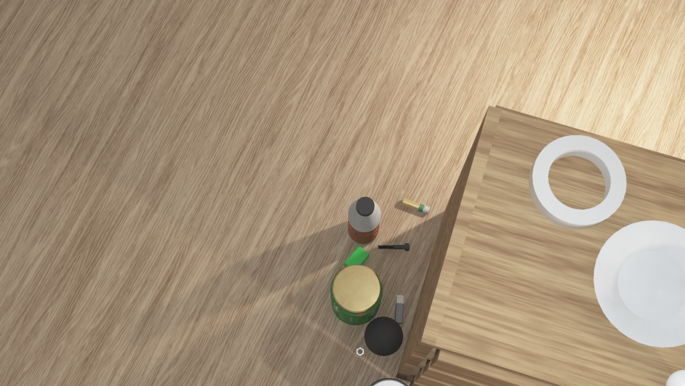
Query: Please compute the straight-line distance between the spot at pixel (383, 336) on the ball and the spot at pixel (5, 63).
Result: 888 millimetres
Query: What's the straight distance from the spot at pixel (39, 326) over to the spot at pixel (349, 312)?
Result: 557 millimetres
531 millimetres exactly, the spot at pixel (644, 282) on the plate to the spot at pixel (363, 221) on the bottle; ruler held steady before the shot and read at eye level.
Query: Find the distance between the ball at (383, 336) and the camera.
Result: 1523 millimetres
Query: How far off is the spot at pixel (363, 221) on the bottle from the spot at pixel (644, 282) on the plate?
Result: 531 millimetres
